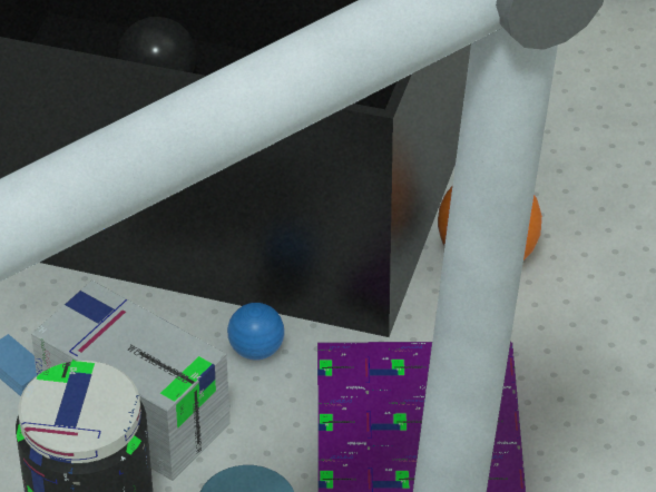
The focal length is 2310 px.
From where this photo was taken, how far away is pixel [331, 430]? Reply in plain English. Roughly 1.669 m from the viewpoint.
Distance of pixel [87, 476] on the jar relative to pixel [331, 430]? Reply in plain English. Roughly 0.24 m in a straight line.
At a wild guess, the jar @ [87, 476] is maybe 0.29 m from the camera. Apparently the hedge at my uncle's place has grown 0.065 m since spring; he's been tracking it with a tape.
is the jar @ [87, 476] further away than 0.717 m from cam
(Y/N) Y.
